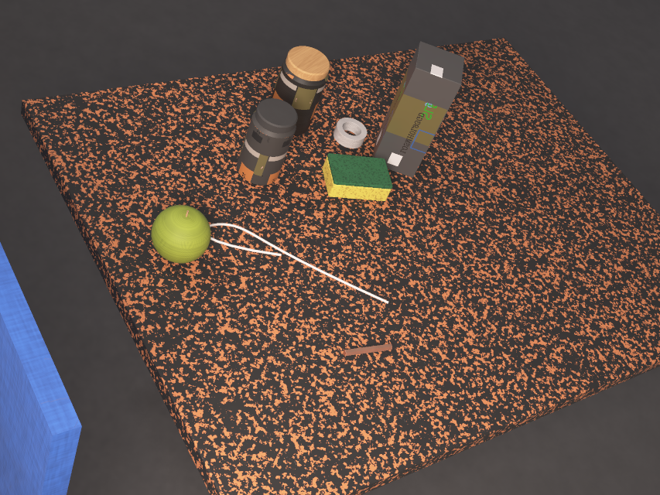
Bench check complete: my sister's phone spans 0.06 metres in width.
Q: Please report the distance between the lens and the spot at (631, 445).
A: 2.15 metres.
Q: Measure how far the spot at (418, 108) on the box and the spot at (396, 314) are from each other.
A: 0.32 metres.
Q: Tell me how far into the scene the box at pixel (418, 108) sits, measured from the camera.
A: 1.45 metres.
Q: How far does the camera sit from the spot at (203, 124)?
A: 1.48 metres.
